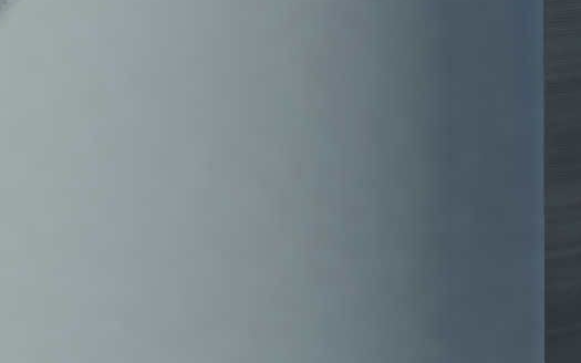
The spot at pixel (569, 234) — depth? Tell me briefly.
About 16.4 inches from the camera.
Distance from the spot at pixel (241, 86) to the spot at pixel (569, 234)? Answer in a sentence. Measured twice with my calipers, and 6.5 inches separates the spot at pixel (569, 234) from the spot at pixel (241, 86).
It comes to 6.5 inches.
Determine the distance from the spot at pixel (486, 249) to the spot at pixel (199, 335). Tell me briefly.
1.3 inches
